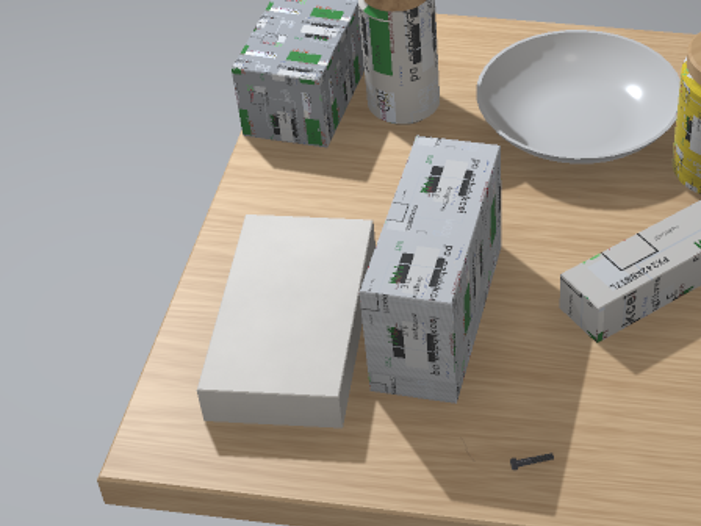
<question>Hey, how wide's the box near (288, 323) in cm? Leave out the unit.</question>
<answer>10</answer>
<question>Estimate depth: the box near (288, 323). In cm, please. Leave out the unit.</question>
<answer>103</answer>
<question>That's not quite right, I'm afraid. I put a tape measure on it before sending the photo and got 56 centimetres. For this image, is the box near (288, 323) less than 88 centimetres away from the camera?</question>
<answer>Yes.</answer>
